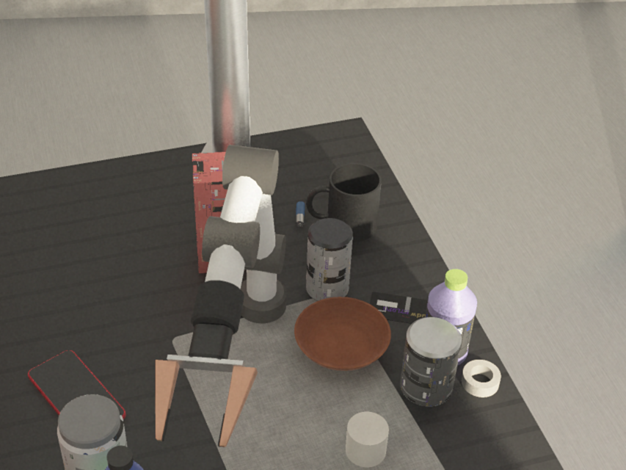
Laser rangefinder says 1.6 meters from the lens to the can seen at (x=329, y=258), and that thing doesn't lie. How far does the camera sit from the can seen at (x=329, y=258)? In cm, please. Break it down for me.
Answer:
Distance = 160.0 cm (given)
No estimate is needed, so the answer is 160.0 cm.
